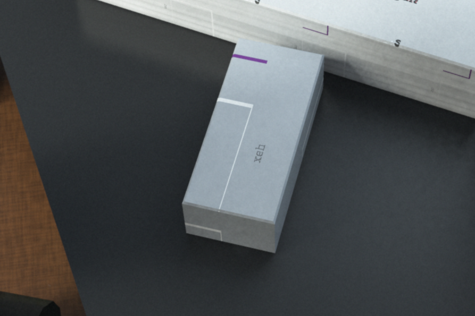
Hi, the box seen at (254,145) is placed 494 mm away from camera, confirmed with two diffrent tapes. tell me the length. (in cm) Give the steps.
Depth = 49.4 cm, as given
Endpoints: (224, 241), (281, 46)
Apparent span = sqrt((281 - 224)**2 + (241 - 46)**2) = 203 px
Focal length ~ 1240 px
Real span = depth * apparent span / focal length = 49.4 * 203 / 1240 = 8.1 cm
